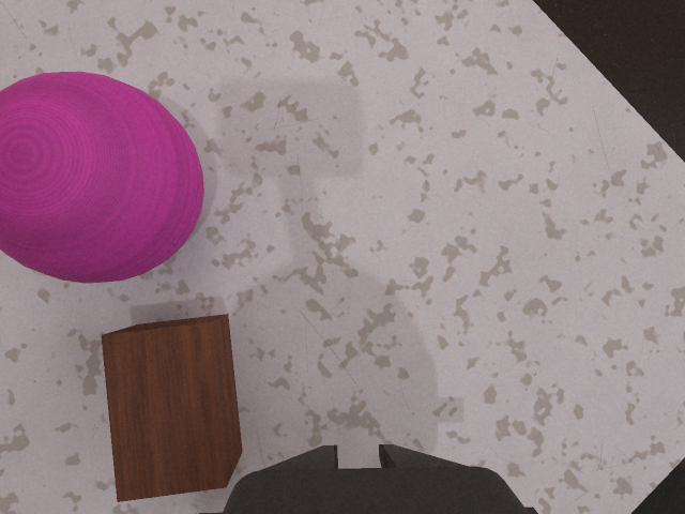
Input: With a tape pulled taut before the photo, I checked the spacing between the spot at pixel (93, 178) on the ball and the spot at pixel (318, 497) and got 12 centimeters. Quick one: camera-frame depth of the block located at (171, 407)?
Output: About 17.2 centimeters
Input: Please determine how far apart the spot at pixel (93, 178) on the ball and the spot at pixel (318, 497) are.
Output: 12 centimeters
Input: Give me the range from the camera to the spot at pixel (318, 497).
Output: About 11.5 centimeters
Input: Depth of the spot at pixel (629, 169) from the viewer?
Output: About 21.8 centimeters
